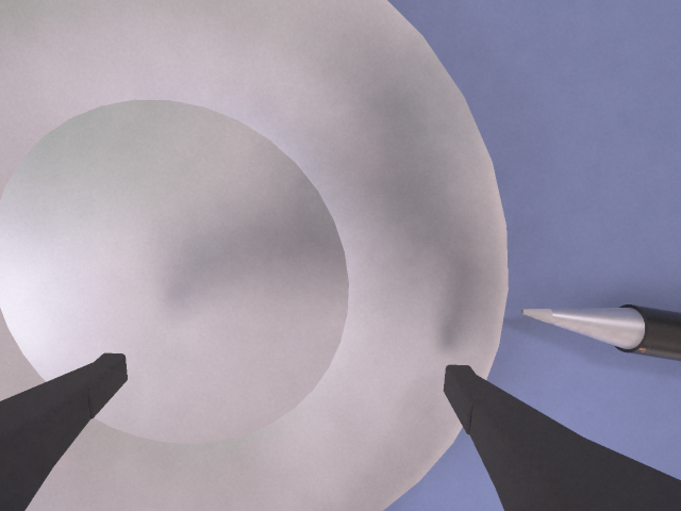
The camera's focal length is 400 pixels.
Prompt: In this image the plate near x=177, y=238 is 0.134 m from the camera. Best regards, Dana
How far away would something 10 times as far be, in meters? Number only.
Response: 1.34

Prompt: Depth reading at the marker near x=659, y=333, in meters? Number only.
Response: 0.137

